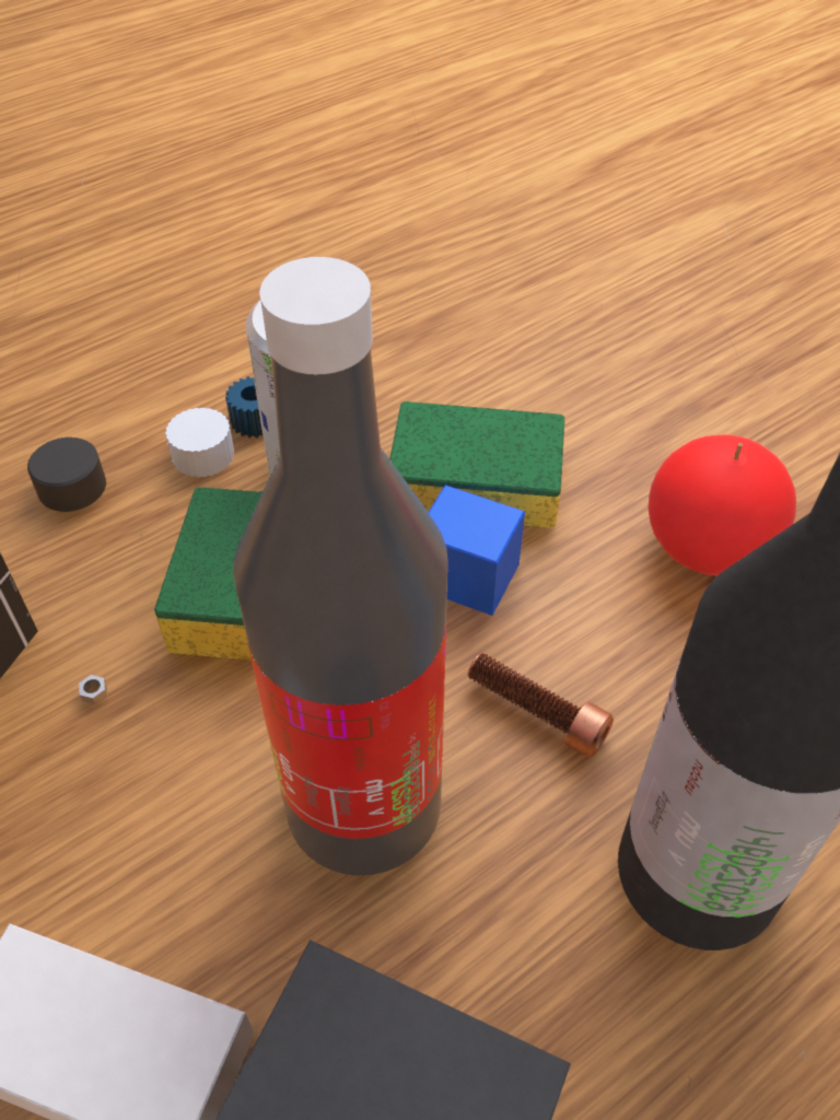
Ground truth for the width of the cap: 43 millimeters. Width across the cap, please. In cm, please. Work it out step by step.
Physical span = 4.3 cm, as given
Answer: 4.3 cm
